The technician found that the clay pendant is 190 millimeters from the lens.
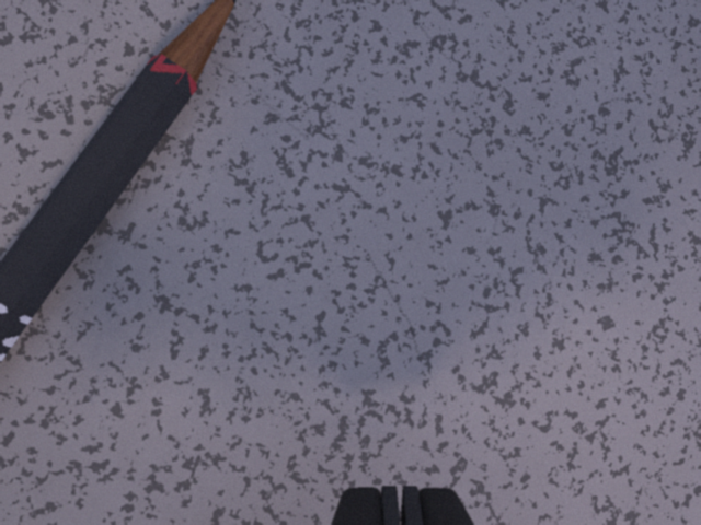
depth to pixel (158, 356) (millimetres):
121
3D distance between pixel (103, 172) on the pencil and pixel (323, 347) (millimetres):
50
